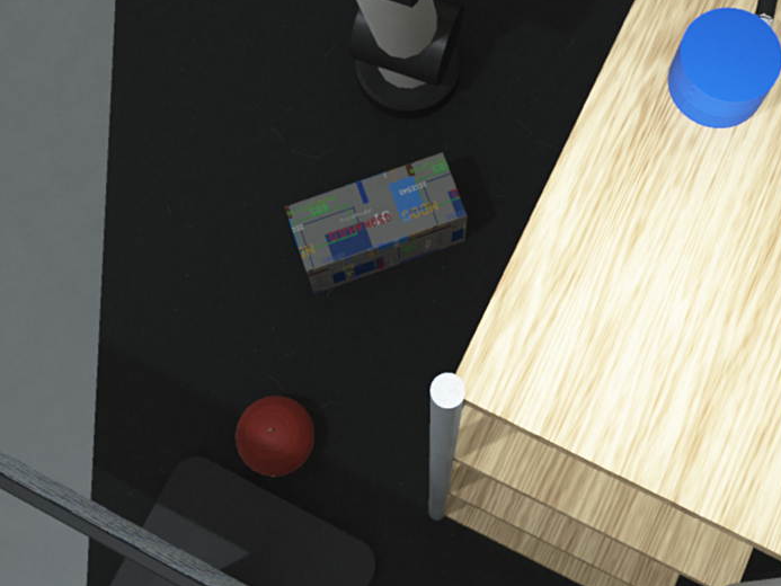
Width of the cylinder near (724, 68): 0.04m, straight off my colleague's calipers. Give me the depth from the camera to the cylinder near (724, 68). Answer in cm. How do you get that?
True size ≈ 4.0 cm (given)
Edges: (678, 45), (769, 90)
Apparent size = √((769 − 678)² + (90 − 45)²) = 102 px
Focal length ≈ 1400 px
Distance from the camera = focal length × true size ÷ apparent size = 1400 × 4.0 ÷ 102 = 54.9 cm
